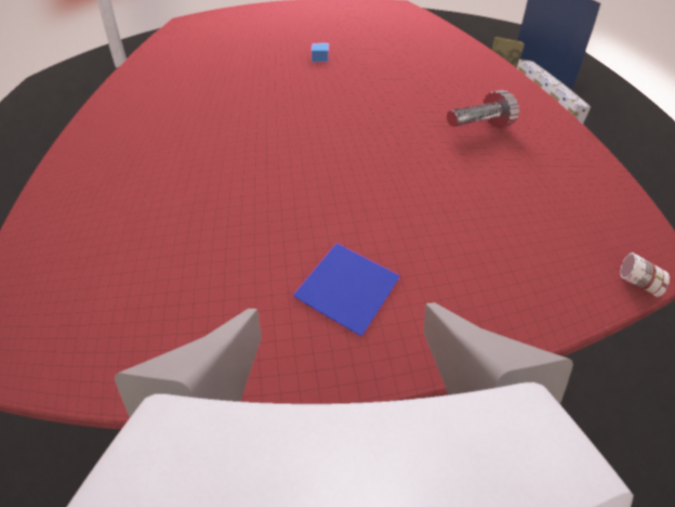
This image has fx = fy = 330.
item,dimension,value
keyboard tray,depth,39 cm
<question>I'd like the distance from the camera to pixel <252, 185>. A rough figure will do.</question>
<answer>Along the camera's viewing axis, pixel <252, 185> is 29 cm out.</answer>
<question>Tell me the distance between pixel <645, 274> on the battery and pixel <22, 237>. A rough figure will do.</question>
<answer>Pixel <645, 274> on the battery and pixel <22, 237> are 64 cm apart.</answer>
